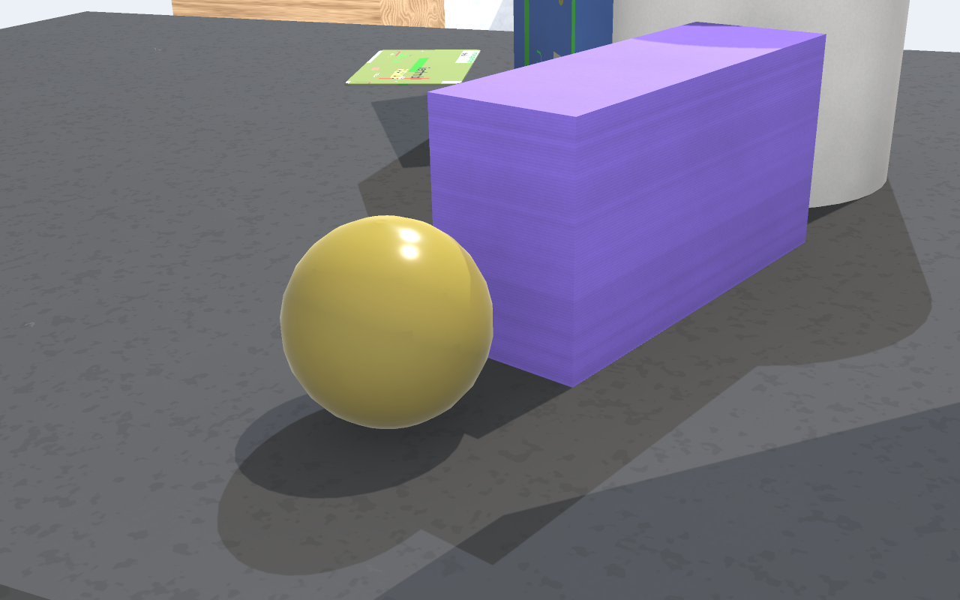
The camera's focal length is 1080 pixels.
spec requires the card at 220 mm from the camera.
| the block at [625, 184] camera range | 217 mm |
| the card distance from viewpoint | 529 mm |
